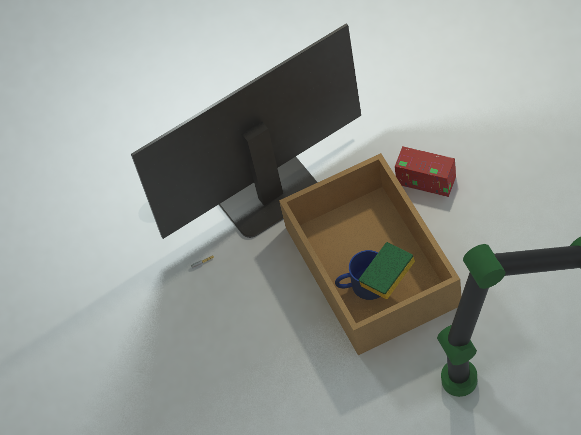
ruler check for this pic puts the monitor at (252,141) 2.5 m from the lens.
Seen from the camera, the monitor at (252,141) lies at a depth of 2.5 m.
